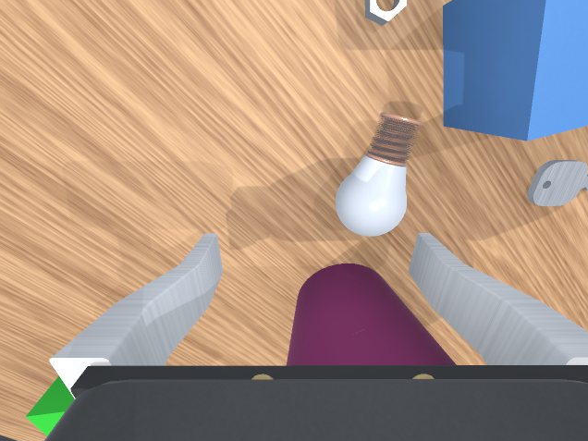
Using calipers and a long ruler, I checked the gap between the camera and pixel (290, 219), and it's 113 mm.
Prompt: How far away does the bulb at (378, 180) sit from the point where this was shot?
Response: 84 mm

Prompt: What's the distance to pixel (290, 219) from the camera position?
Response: 113 mm

